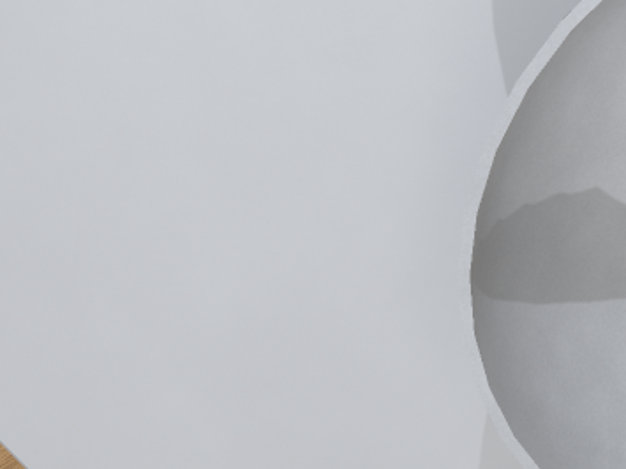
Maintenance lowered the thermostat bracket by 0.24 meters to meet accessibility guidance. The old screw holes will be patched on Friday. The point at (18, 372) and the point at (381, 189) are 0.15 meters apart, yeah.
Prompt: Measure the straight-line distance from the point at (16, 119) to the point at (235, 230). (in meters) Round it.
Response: 0.08 meters

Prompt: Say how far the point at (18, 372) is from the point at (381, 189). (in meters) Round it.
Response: 0.15 meters

